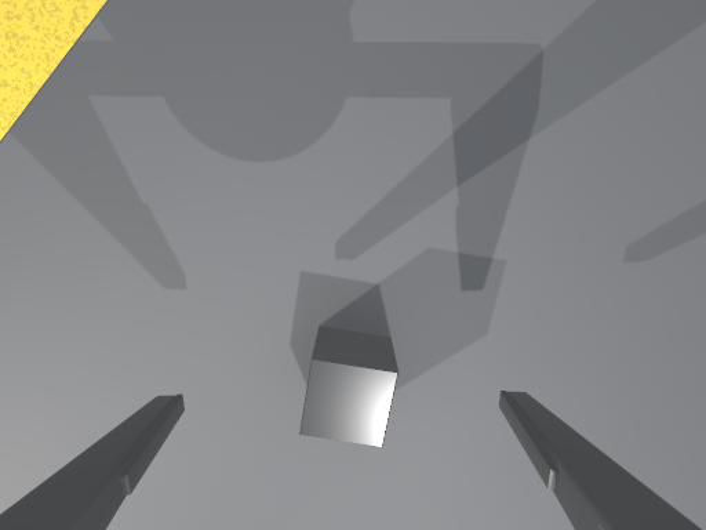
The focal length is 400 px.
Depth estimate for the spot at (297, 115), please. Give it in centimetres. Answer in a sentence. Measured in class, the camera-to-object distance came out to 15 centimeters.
The camera is 15 centimeters from the spot at (297, 115).
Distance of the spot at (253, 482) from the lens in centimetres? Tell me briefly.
19 centimeters from the camera.
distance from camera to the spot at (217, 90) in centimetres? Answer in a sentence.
That's 15 centimeters.
